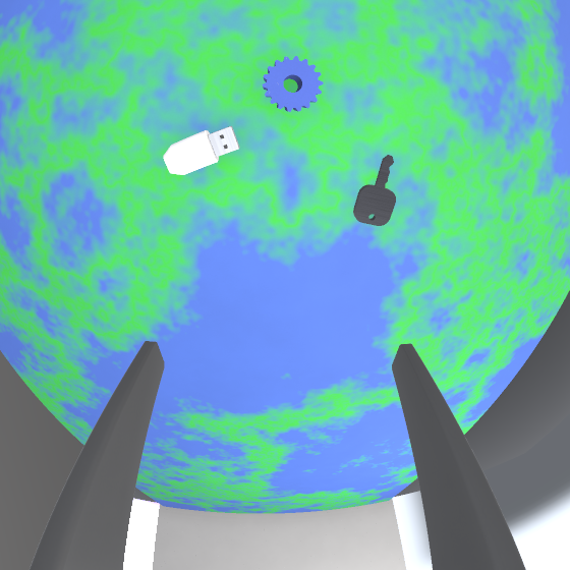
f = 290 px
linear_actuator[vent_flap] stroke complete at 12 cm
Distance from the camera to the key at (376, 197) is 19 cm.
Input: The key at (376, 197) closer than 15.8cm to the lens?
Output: No
